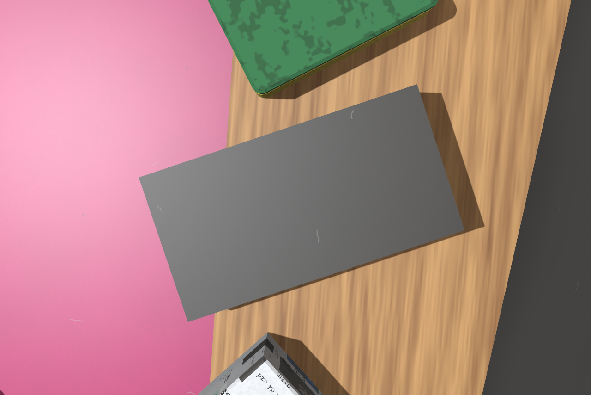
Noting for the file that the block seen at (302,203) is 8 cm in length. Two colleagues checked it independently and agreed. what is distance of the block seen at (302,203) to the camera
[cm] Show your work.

Actual size = 8.0 cm, as given
Endpoints: (163, 249), (440, 157)
Apparent size = √((440 - 163)² + (249 - 157)²) = 292 px
Focal length ≈ 1020 px
Depth = focal length · actual size / apparent size = 1020 · 8.0 / 292 = 27.9 cm
